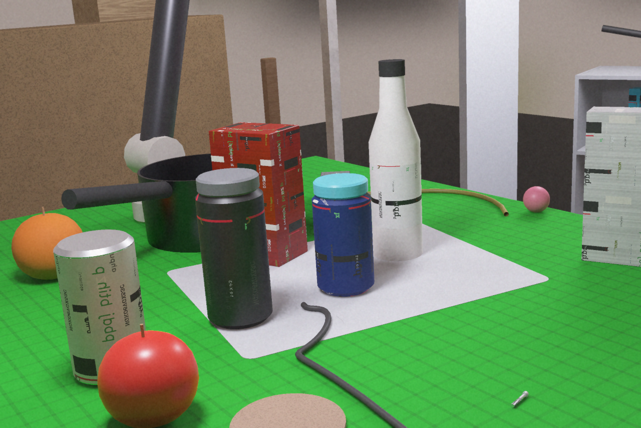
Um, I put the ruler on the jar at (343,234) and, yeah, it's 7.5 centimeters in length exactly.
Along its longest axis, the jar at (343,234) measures 7.5 centimeters.
